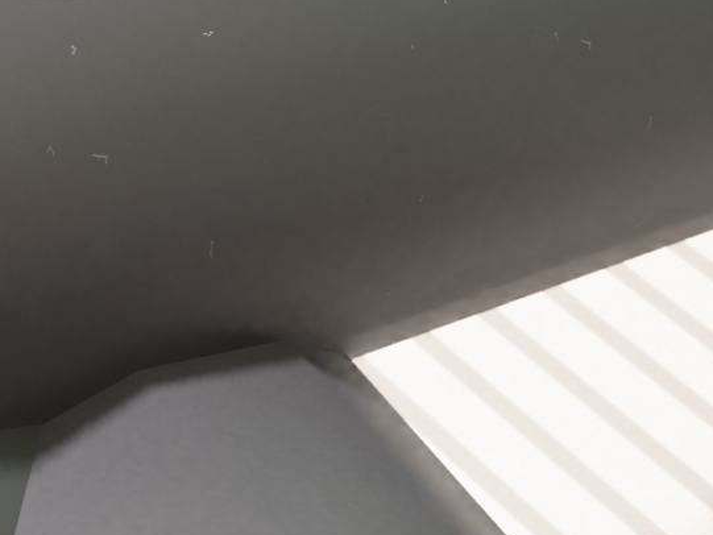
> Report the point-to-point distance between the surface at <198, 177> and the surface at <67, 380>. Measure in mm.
about 18 mm
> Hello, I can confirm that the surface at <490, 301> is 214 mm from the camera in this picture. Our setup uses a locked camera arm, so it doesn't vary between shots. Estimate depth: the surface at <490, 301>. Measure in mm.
214 mm
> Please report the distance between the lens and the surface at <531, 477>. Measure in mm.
about 468 mm
